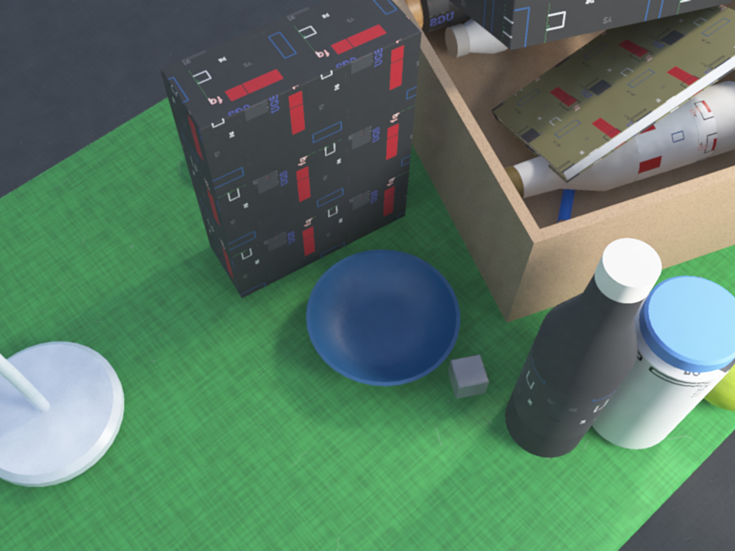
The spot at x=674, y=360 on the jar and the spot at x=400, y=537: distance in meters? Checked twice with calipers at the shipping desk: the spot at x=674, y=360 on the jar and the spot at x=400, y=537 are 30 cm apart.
0.3 m
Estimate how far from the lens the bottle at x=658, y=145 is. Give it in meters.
0.914 m
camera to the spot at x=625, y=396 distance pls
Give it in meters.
0.735 m
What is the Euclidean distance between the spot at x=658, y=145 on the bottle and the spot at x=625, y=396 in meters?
0.323 m
